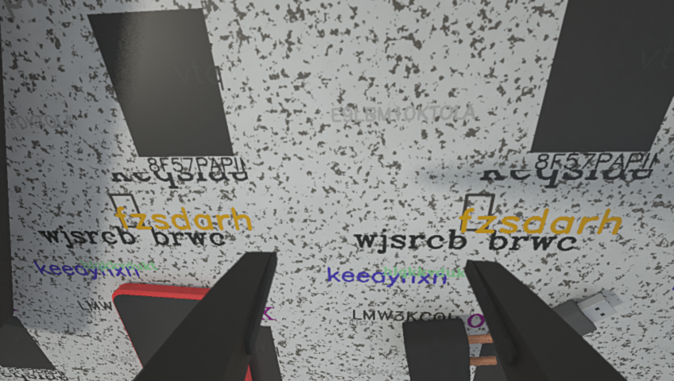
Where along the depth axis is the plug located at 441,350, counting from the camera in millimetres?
Roughly 175 millimeters.

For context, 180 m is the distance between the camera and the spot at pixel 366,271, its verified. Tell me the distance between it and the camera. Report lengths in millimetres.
Roughly 177 millimeters. The 180 m figure must have the wrong number or unit.

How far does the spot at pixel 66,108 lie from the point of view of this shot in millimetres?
145 millimeters, roughly.

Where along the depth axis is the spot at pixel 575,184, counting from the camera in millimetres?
Maybe 143 millimeters.

